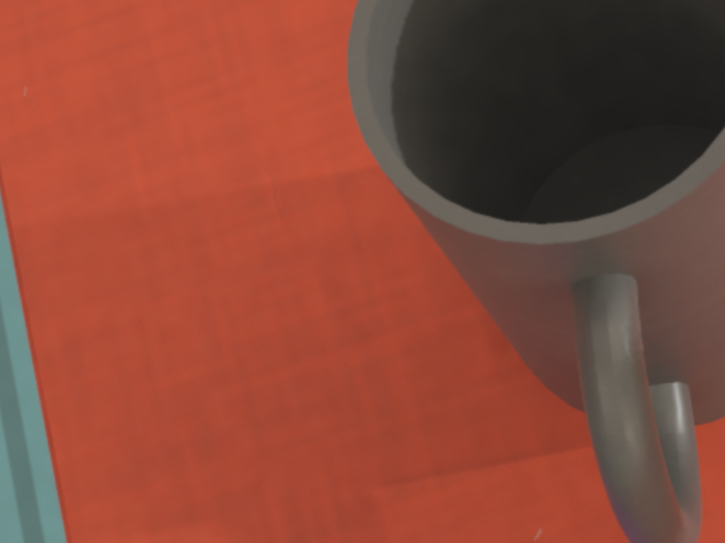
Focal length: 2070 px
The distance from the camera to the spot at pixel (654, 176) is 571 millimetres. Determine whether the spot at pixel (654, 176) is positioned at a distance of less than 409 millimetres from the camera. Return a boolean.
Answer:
false
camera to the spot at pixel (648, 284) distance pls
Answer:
~443 millimetres
